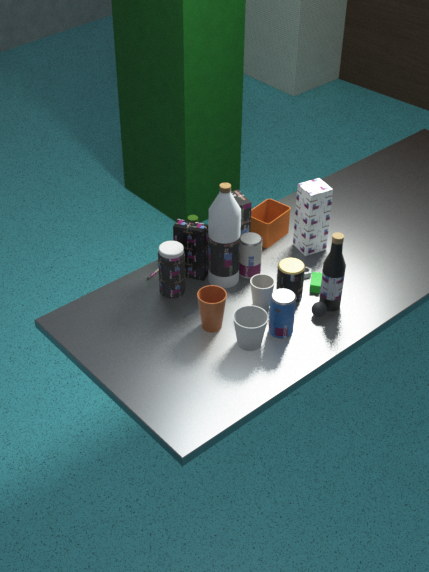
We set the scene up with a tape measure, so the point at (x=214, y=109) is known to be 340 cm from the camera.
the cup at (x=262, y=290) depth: 205 cm.
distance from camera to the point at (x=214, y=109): 340 cm.
